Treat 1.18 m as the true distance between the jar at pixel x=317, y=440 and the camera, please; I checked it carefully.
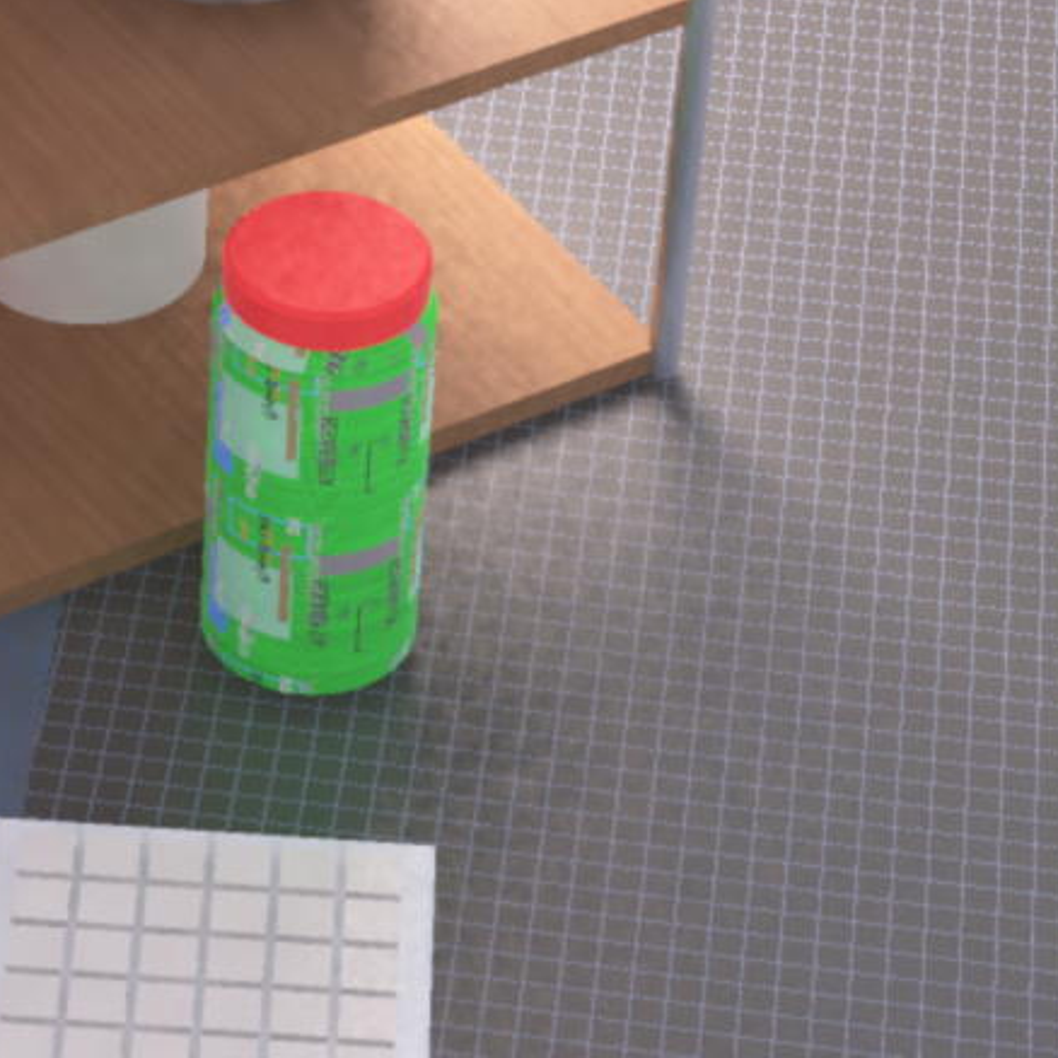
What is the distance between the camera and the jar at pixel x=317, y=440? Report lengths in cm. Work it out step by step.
Depth ≈ 118.0 cm (as stated)
So the depth is 118.0 cm.
